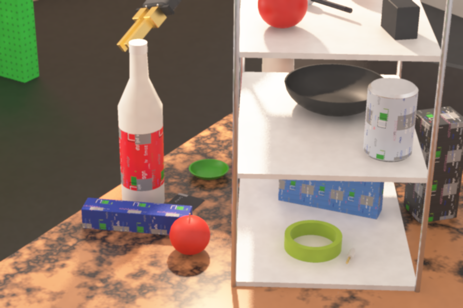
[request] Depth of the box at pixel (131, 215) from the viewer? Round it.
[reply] 1.7 metres
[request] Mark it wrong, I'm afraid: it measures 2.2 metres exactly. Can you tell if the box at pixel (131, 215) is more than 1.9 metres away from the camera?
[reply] yes
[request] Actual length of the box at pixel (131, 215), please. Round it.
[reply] 0.2 metres
